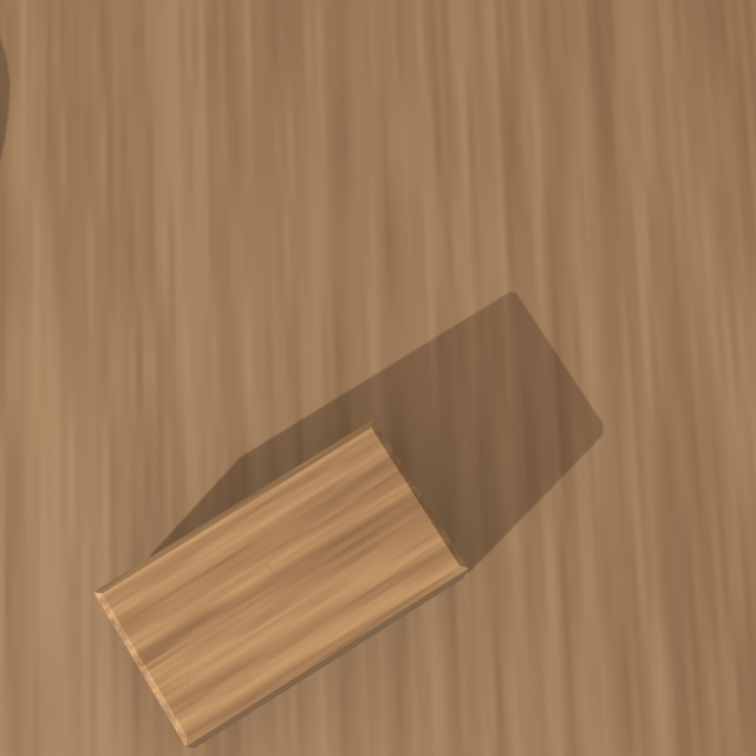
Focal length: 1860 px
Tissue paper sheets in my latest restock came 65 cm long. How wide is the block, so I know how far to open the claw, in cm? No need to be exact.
4
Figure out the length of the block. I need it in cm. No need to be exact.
7
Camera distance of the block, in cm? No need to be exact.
38
